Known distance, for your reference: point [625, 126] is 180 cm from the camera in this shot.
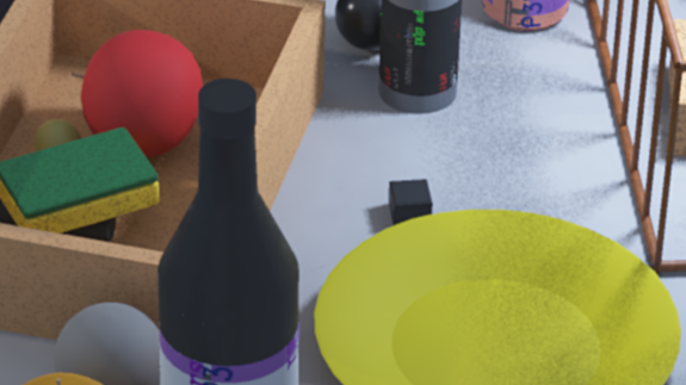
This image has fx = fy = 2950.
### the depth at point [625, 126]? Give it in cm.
180

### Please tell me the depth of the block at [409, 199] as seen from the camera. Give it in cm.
172

